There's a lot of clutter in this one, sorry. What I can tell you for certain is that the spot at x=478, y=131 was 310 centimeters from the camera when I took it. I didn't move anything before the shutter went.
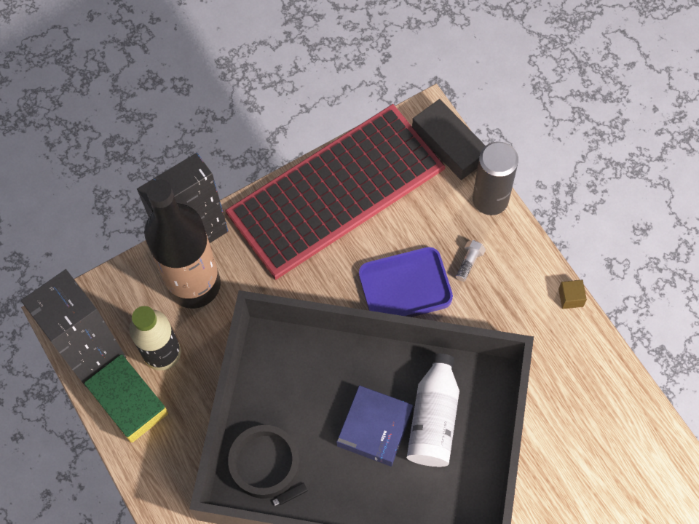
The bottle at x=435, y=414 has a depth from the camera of 177 centimeters.
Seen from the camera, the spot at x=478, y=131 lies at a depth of 310 centimeters.
